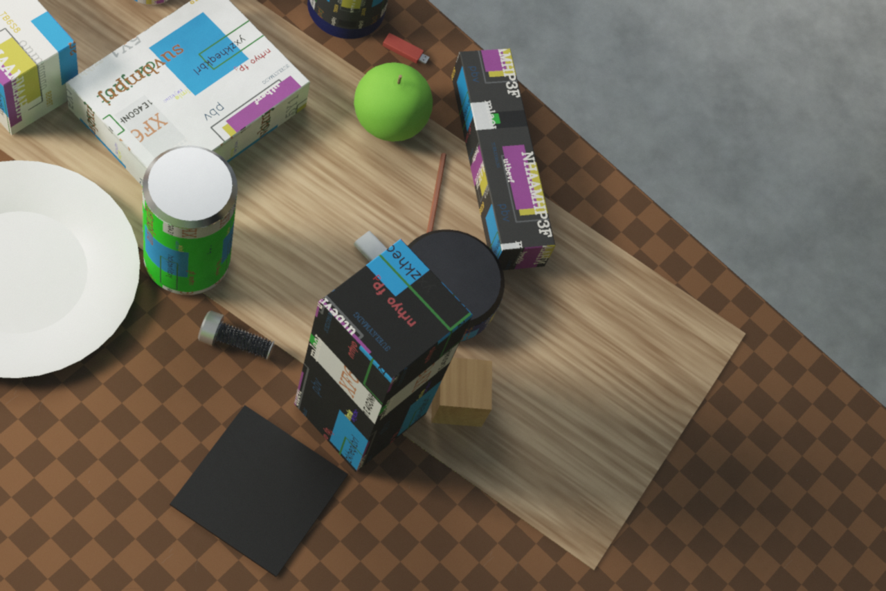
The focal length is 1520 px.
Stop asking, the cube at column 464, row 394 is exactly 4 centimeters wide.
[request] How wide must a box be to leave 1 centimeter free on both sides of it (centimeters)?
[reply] It works out to 6 centimeters.
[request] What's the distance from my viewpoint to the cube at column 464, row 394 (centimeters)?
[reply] Depth: 111.3 centimeters.
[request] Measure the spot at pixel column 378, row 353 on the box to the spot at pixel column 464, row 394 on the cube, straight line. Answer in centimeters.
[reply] 17.6 centimeters
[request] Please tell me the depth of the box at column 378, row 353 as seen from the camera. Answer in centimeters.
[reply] That's 95 centimeters.
